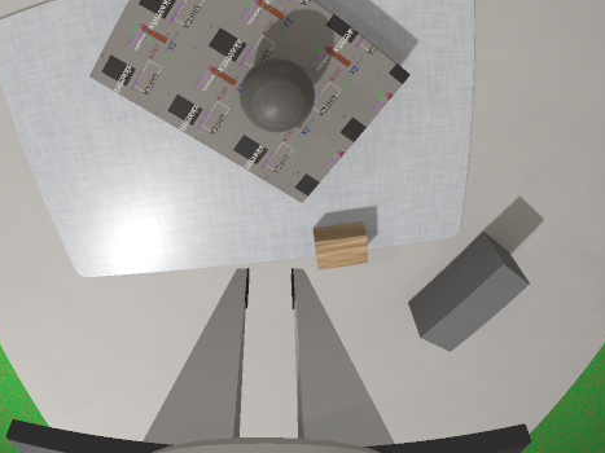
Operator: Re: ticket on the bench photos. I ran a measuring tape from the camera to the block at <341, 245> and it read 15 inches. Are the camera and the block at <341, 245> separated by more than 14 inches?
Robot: Yep.
